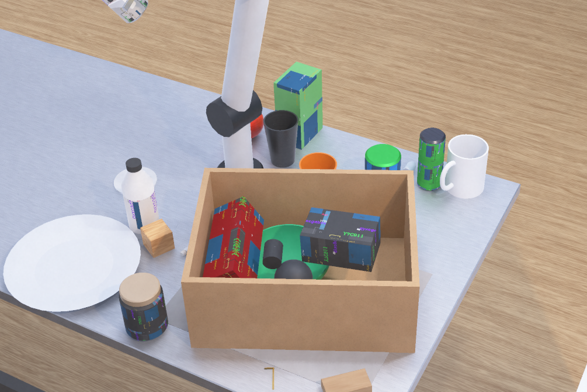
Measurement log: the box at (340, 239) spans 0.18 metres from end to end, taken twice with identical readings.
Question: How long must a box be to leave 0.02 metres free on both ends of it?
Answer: 0.22 metres

